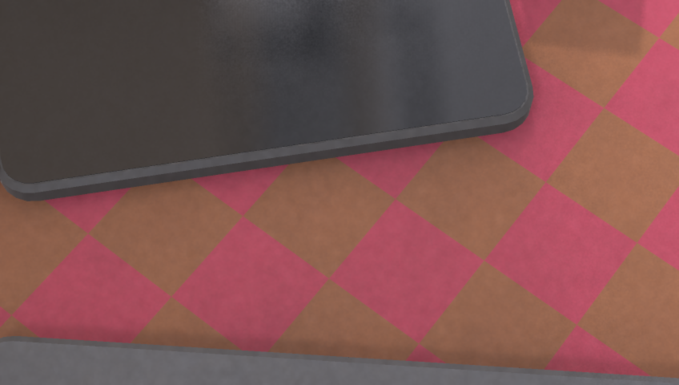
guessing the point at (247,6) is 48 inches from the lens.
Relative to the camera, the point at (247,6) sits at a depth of 14.4 inches.
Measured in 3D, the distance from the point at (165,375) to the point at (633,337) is 4.6 inches.
